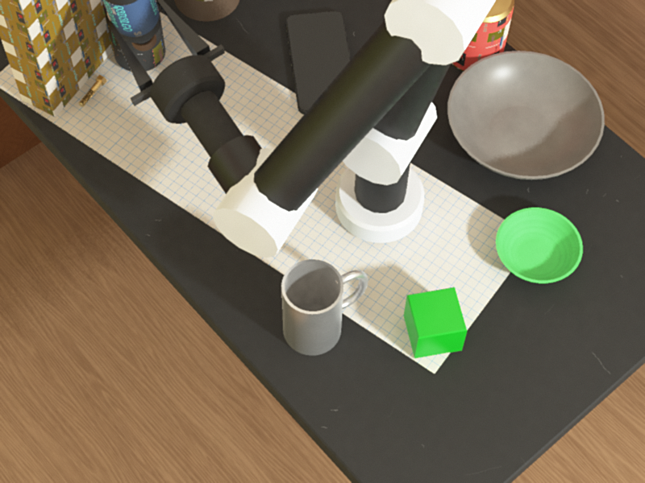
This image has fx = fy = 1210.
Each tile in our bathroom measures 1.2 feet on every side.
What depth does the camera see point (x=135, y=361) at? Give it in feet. 7.3 feet
